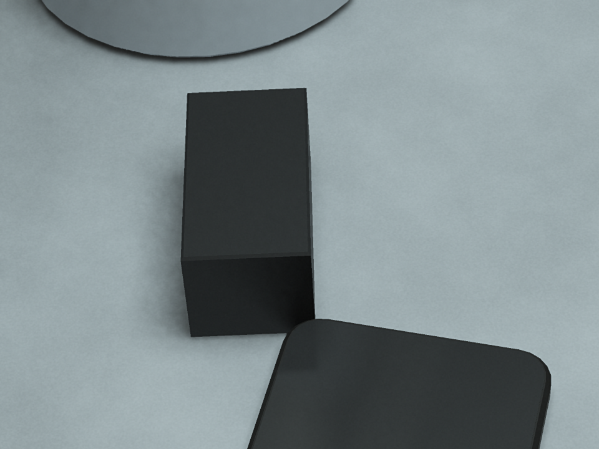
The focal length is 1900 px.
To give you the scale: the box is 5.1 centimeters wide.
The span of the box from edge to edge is 5.1 centimeters.
